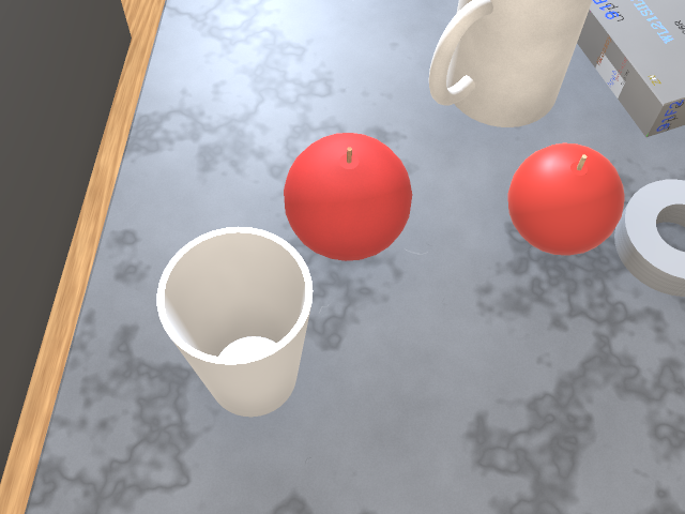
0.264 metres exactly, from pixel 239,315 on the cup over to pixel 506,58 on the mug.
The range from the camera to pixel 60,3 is 1.467 metres.
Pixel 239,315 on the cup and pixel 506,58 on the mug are 0.264 metres apart.
